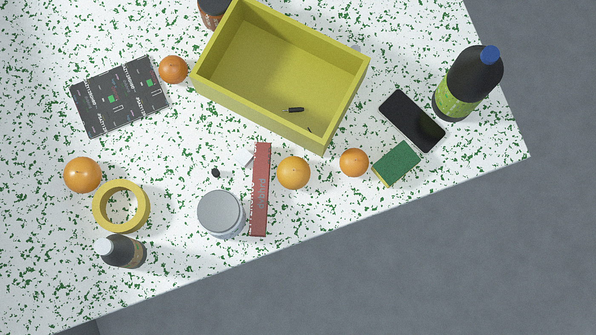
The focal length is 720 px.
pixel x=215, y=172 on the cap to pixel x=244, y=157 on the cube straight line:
0.07 m.
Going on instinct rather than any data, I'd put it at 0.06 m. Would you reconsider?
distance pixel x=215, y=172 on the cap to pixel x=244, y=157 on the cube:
0.07 m.
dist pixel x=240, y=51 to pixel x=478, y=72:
0.53 m.
